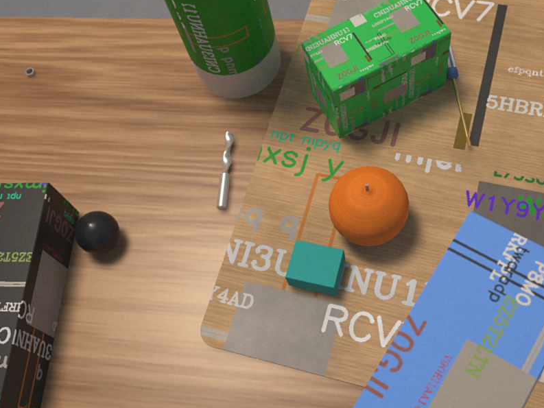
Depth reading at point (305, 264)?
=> 58.6 centimetres
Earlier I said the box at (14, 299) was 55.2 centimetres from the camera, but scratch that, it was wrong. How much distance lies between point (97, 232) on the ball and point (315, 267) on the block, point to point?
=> 19.7 centimetres
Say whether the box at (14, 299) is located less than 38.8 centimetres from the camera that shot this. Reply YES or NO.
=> NO
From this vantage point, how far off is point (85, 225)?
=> 61.9 centimetres
